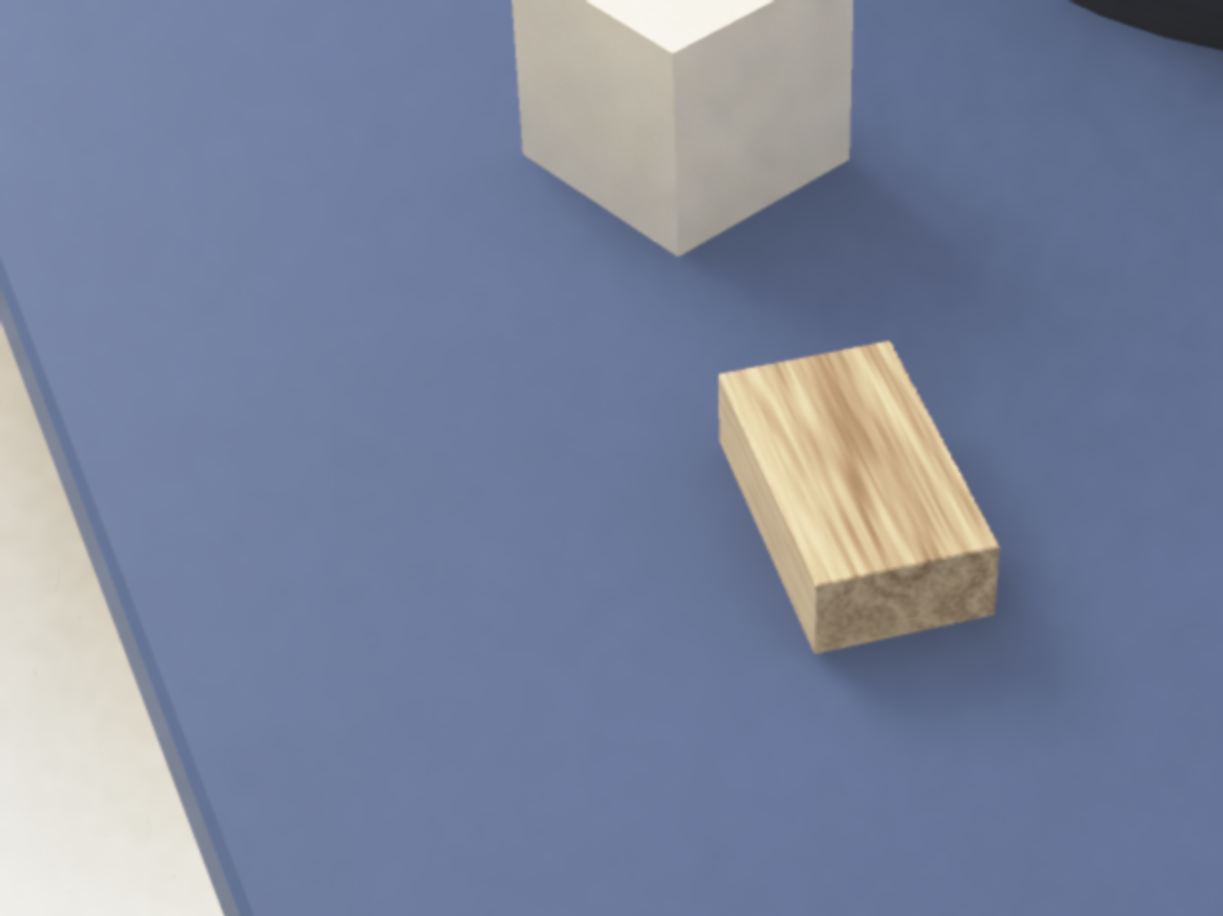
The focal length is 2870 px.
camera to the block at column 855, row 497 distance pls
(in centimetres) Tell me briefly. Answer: It's roughly 53.6 centimeters from the lens.
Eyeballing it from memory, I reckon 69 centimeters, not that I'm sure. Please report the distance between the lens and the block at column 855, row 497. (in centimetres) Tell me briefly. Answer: Looks like 53.6 centimeters.
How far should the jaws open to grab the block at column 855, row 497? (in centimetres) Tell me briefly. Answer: Just about 3.8 centimeters.
